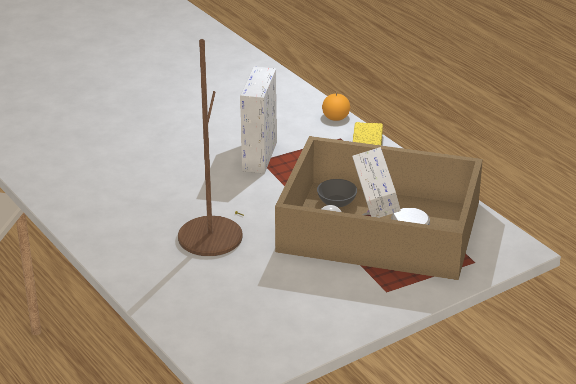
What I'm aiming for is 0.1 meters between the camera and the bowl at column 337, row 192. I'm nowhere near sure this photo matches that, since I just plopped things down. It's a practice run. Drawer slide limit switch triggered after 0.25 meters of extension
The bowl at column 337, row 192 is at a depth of 3.1 meters.
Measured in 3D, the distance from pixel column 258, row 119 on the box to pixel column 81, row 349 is 1.1 meters.
